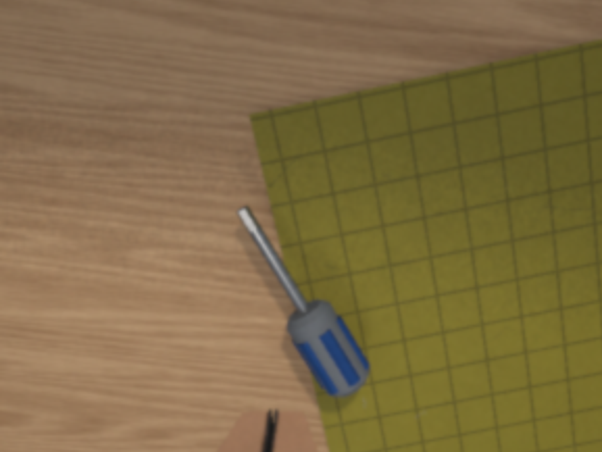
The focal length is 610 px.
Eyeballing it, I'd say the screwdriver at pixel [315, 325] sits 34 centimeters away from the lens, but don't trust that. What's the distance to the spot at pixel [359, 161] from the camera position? about 26.2 centimeters
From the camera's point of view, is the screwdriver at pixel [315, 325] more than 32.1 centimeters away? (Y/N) N
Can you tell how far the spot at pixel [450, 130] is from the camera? about 25.9 centimeters
